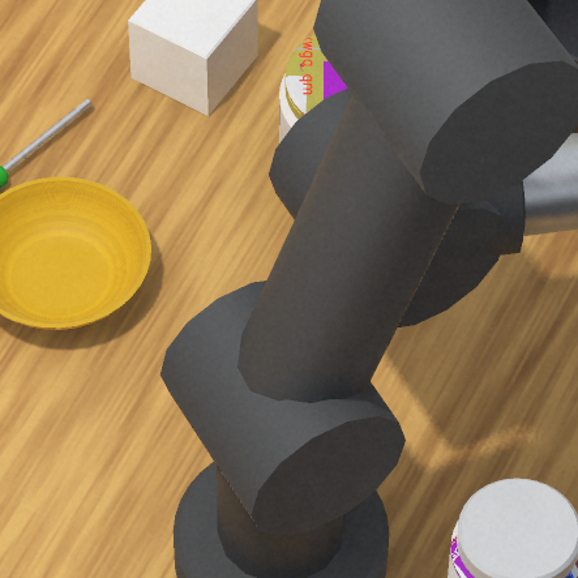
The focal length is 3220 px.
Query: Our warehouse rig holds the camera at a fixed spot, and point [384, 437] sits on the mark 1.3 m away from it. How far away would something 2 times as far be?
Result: 2.6 m
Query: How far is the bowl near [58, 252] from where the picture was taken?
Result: 1.51 m
